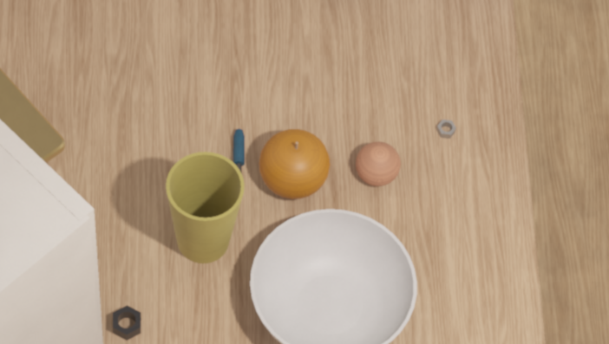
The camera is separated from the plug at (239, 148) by 1.9 meters.
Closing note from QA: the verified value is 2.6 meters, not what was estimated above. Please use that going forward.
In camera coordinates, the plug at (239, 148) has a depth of 2.6 meters.
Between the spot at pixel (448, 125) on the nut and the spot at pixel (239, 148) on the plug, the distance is 0.3 meters.
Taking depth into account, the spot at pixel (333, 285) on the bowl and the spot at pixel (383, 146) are 0.2 meters apart.
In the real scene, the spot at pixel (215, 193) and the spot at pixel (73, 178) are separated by 0.2 meters, point to point.
